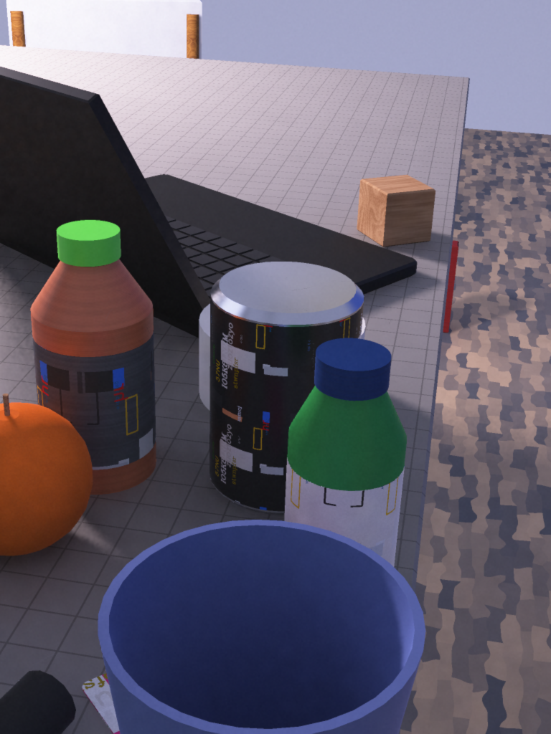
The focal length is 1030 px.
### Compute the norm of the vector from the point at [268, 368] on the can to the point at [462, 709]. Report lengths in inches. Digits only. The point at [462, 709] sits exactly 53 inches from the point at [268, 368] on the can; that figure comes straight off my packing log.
53

